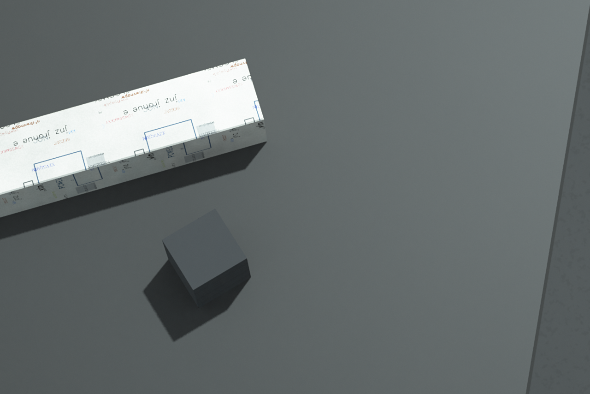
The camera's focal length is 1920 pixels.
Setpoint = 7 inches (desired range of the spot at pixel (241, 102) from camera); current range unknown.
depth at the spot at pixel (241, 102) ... 45 inches
